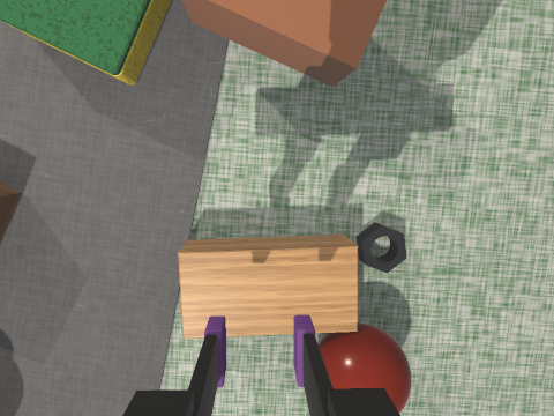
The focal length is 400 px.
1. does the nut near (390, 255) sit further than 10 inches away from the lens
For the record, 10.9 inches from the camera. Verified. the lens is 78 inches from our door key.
Yes
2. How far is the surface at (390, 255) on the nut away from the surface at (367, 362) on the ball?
3 inches
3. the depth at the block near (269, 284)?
9.5 inches
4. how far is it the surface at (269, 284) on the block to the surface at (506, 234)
7 inches
